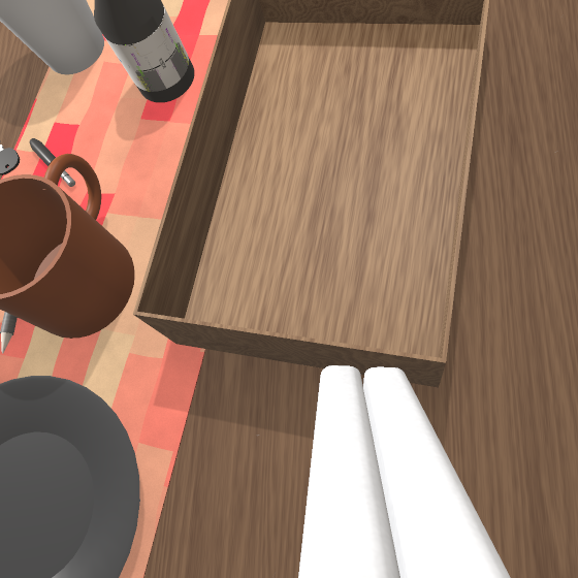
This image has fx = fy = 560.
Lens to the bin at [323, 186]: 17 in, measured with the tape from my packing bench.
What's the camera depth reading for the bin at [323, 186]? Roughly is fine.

The bin at [323, 186] sits 17 in from the camera.

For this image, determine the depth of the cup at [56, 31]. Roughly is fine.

Along the camera's viewing axis, the cup at [56, 31] is 19 in out.

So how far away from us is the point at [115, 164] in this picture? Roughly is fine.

The distance between the lens and the point at [115, 164] is 19 in.

